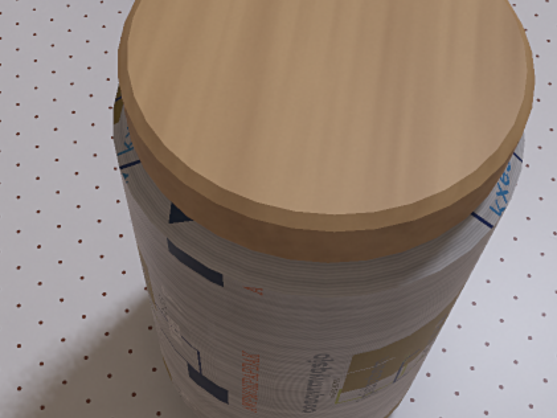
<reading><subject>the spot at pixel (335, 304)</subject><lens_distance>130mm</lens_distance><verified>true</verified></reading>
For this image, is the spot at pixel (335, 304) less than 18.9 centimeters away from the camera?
Yes.
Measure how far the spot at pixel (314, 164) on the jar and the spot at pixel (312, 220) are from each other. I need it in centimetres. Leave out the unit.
0.9
